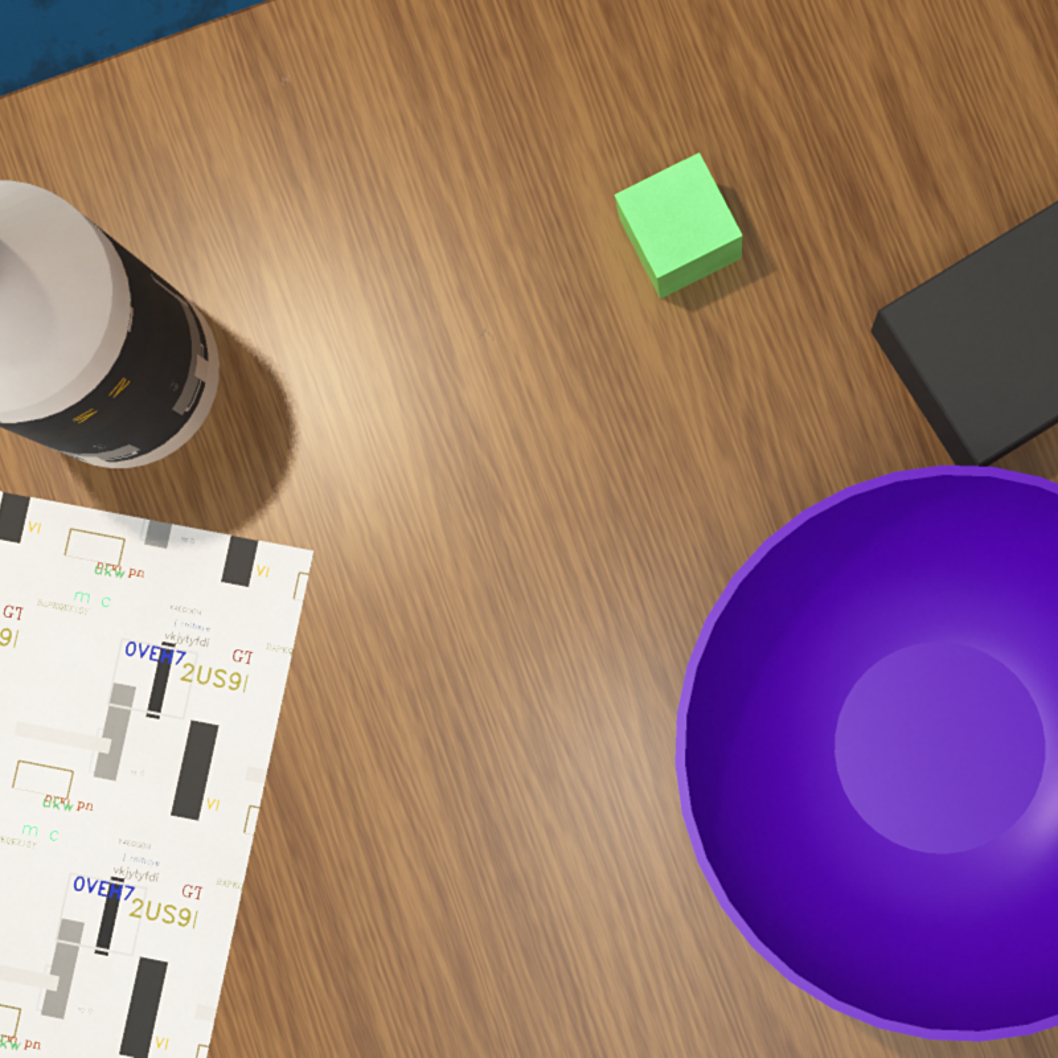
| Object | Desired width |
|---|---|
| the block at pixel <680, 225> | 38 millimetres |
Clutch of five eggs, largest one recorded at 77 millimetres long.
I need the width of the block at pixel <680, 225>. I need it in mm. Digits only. 34
